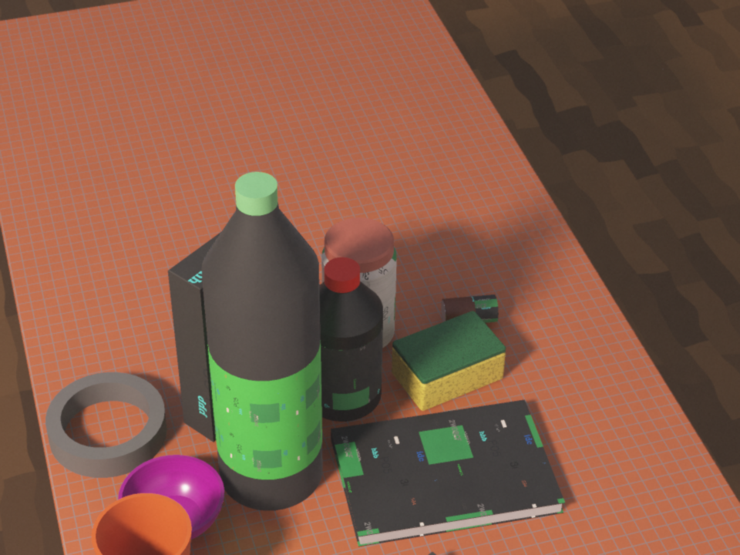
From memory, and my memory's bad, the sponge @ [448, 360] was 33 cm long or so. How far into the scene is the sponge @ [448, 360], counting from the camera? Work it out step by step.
Real size ≈ 9.7 cm
Opposite edges: (398, 380), (499, 339)
Size in the image = √((499 − 398)² + (380 − 339)²) = 109 px
Focal length ≈ 1510 px
Distance = focal length × real size ÷ size in the image = 1510 × 9.7 ÷ 109 = 134.4 cm
